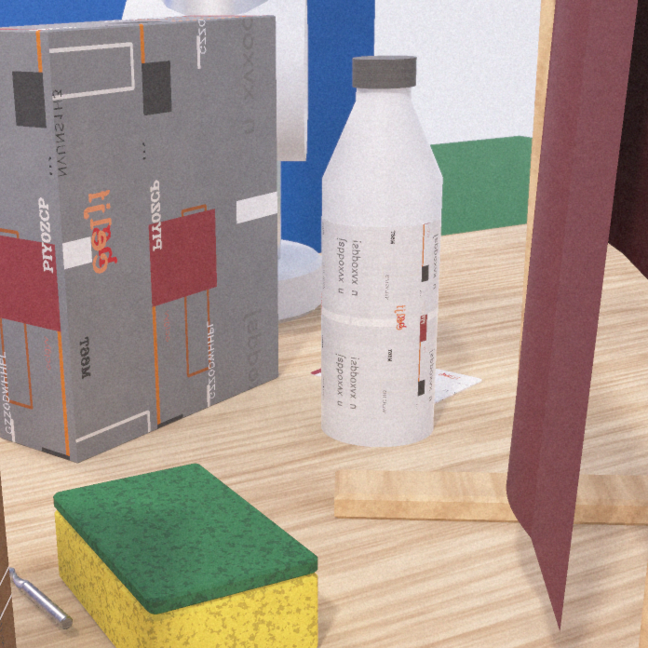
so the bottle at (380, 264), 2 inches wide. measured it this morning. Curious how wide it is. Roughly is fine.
2 inches
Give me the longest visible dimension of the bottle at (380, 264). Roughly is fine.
7 inches
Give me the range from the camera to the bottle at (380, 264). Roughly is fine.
20 inches
